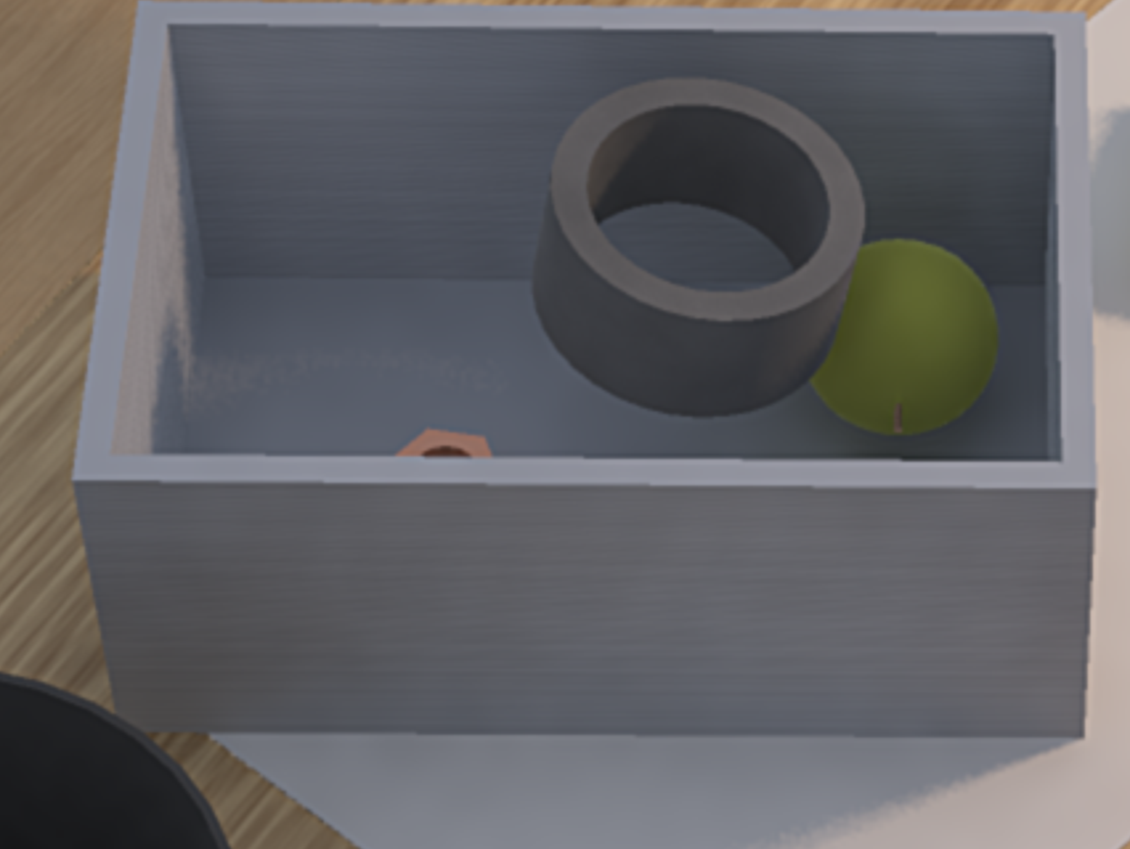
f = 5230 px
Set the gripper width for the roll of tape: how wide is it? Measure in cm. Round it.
Roughly 10 cm

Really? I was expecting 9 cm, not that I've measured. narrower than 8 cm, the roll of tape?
No

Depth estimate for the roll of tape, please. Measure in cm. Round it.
Roughly 166 cm

